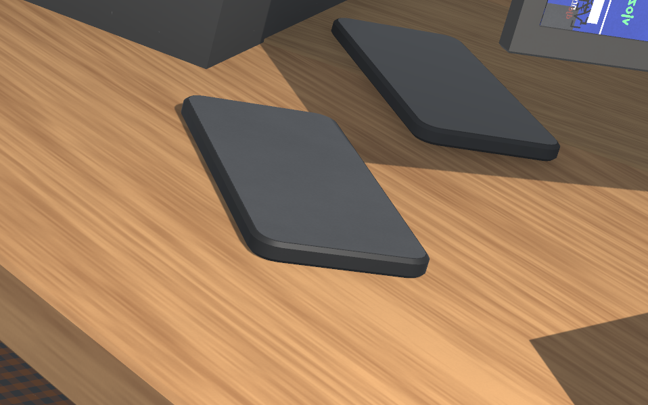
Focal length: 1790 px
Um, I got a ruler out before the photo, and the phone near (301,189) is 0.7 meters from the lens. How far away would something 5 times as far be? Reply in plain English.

That comes to 3.5 meters.

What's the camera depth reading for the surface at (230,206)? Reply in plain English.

The surface at (230,206) sits 0.68 meters from the camera.

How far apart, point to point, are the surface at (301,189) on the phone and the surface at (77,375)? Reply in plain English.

Straight-line distance, the surface at (301,189) on the phone to the surface at (77,375): 0.158 meters.

